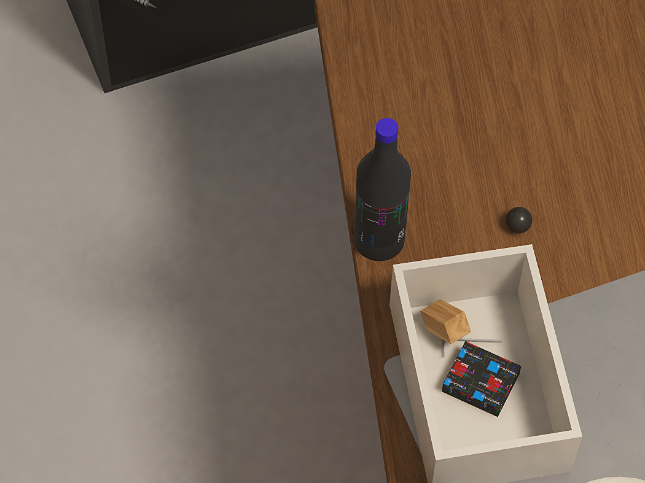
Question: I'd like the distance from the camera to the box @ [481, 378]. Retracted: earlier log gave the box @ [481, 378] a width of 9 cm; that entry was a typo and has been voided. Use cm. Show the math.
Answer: Real span ≈ 8.8 cm
Endpoints: (453, 365), (510, 391)
Span in the image = √((510 - 453)² + (391 - 365)²) = 63 px
Focal length ≈ 1890 px
Depth = focal length · real span / span in the image = 1890 · 8.8 / 63 = 264.0 cm
